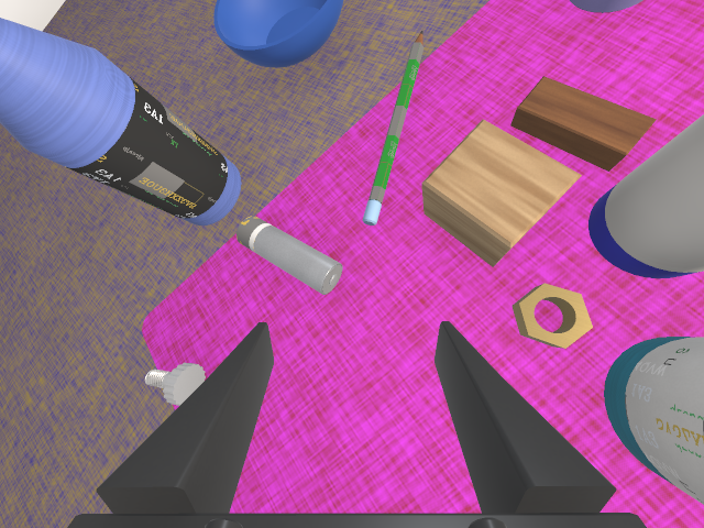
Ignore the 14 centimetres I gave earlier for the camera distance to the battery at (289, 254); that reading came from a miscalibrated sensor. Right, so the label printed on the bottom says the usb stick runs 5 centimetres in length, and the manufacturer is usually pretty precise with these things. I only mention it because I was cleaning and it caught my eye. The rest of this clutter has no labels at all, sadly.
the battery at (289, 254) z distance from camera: 16 centimetres.
